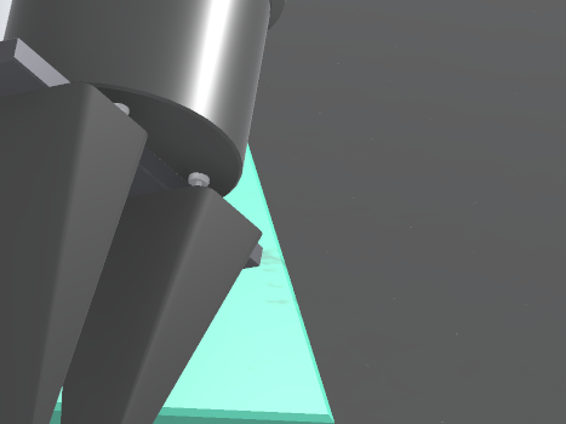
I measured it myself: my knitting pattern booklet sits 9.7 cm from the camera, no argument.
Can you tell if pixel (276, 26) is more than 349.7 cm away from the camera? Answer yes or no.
yes

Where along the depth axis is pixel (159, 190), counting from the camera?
approx. 71.9 cm

